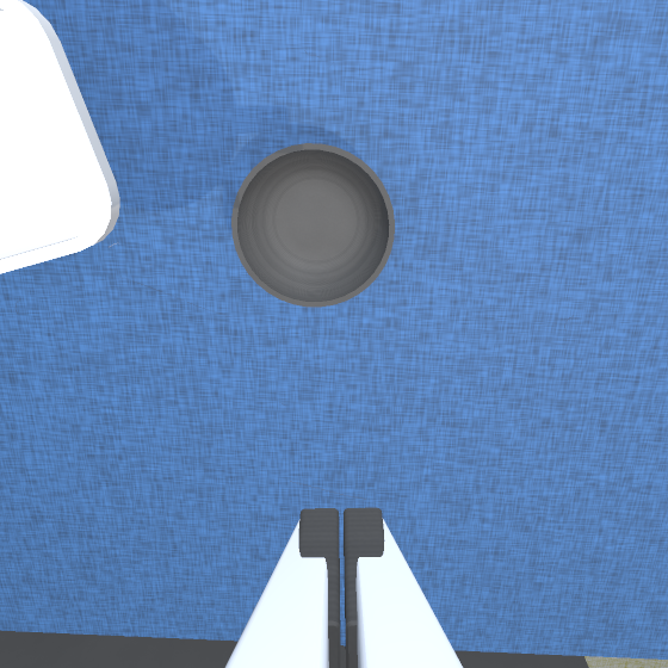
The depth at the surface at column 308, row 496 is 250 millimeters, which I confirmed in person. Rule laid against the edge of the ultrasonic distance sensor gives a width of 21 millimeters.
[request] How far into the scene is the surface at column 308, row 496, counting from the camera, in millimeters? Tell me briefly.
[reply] Using the given value, 250 millimeters.
